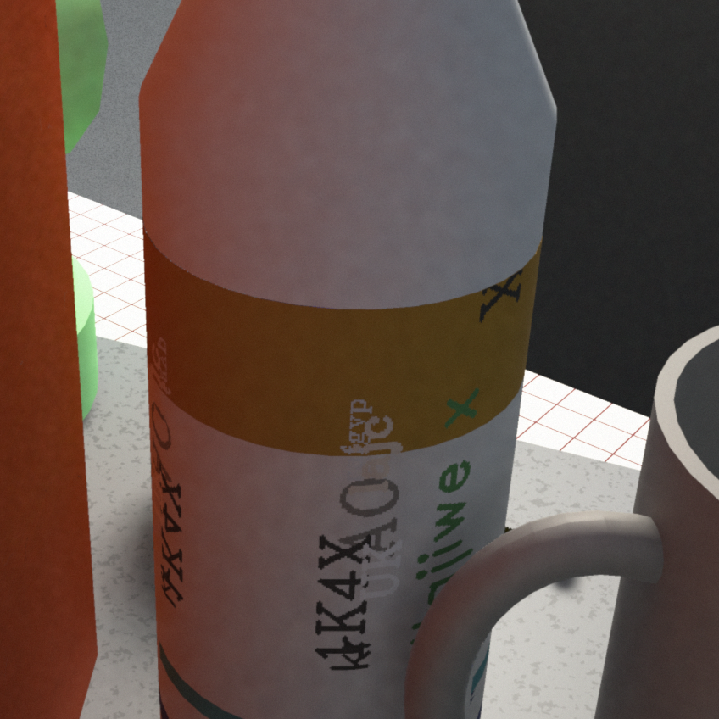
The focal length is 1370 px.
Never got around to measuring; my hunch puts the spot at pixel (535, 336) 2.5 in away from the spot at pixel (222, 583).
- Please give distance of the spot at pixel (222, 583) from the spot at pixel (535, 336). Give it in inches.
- 21.6 in
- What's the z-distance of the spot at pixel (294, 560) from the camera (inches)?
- 8.6 in
